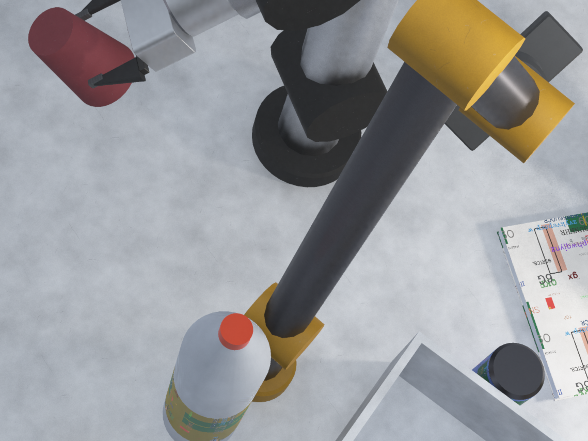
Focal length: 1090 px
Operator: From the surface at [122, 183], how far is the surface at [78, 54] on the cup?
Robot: I'd say 380mm.
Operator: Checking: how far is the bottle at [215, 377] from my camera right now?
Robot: Its depth is about 1019mm.
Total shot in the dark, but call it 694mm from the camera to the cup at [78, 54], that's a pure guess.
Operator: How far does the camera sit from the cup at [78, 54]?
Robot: 996mm or so.
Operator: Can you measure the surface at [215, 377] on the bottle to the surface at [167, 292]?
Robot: Roughly 311mm.
